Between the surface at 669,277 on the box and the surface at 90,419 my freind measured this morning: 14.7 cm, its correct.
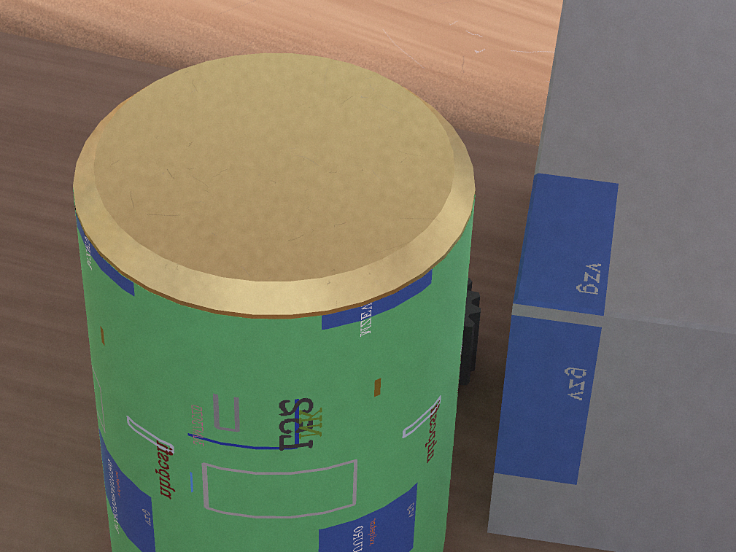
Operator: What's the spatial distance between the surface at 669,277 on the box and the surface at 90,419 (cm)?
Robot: 14.7 cm
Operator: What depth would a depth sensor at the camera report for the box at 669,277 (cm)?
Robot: 37 cm
